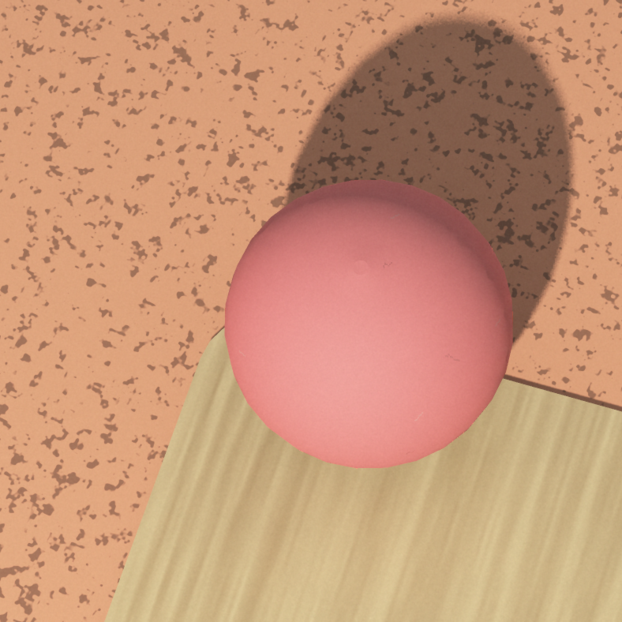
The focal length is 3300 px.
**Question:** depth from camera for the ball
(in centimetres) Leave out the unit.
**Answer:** 62.1

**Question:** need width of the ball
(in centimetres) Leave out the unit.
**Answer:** 5.6

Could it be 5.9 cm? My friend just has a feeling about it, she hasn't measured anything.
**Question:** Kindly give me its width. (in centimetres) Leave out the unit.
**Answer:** 5.6

